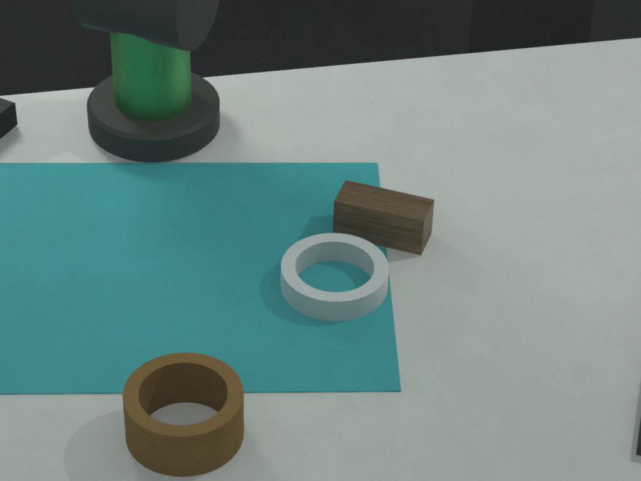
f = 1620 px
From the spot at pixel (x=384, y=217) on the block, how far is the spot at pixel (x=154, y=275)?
0.23 metres.
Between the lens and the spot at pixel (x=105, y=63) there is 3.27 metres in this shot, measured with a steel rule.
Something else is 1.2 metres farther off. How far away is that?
4.47 metres.
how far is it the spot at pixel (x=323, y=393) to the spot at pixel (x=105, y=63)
1.94 metres.
